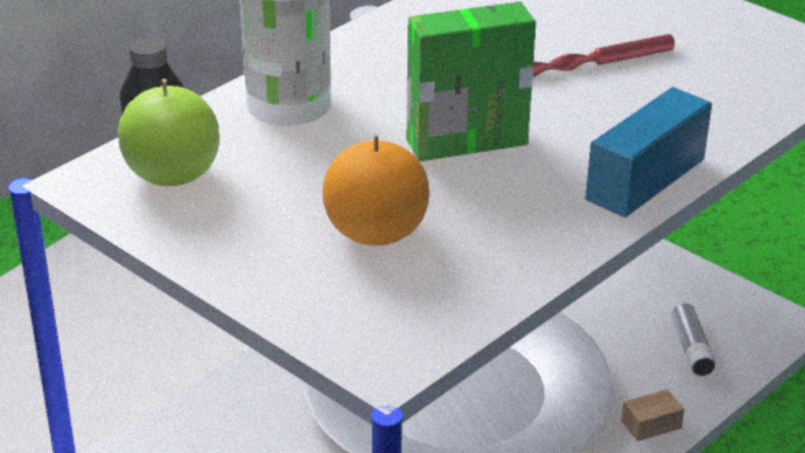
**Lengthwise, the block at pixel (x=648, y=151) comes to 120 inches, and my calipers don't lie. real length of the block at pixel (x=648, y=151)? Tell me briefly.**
Roughly 3.8 inches. The 120 inches figure must have the wrong number or unit.

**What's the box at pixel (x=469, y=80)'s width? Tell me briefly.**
Close to 3 inches.

